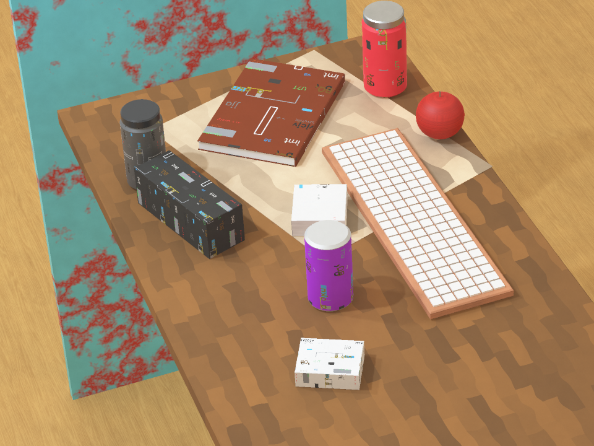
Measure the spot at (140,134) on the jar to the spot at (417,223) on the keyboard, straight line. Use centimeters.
44 centimetres

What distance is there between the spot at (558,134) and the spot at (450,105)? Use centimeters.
151 centimetres

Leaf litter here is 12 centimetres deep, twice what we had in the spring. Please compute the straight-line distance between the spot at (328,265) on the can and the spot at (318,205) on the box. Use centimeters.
22 centimetres

